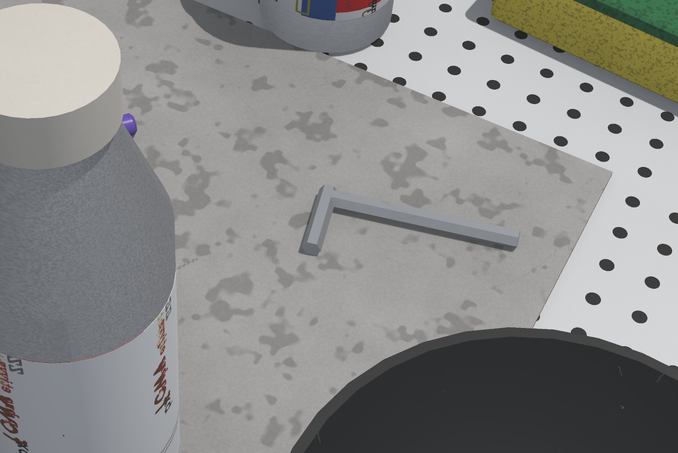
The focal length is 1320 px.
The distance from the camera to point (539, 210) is 16.8 inches.
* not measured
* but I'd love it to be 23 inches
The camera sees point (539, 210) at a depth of 16.8 inches.
